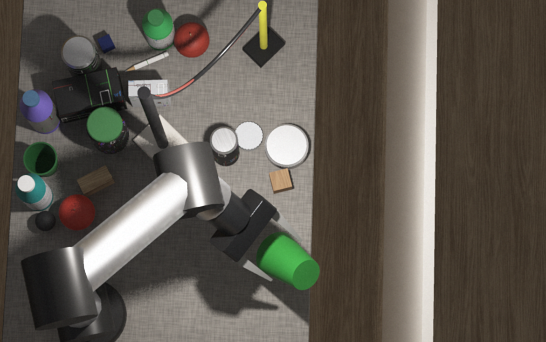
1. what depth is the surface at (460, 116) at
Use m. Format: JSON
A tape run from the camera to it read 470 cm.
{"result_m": 4.7}
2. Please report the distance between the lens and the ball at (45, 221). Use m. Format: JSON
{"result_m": 3.49}
